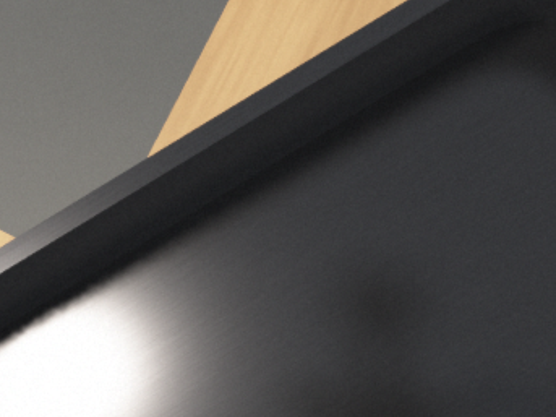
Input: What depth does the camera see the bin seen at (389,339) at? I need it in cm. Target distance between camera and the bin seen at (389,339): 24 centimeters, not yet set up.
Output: 25.8 centimeters
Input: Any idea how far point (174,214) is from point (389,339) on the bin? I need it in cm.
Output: 7.9 centimeters
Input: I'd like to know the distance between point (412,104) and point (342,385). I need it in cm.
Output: 9.3 centimeters
